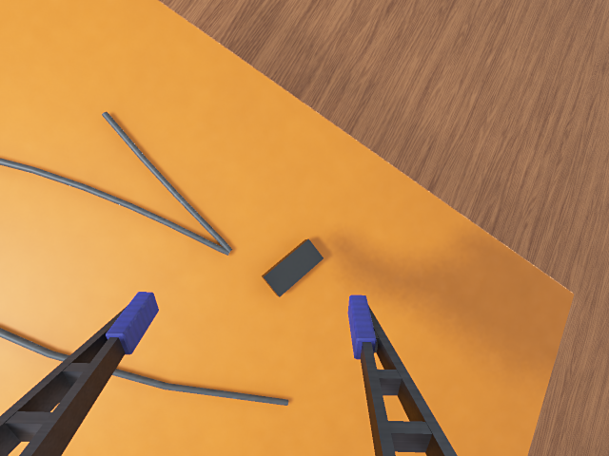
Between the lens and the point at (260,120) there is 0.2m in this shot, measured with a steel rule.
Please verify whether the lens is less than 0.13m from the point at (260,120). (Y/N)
N
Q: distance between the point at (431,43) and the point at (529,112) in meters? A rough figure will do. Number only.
0.45
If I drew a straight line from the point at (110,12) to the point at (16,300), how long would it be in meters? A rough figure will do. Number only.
0.17
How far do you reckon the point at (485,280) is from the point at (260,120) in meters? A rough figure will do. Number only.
0.22
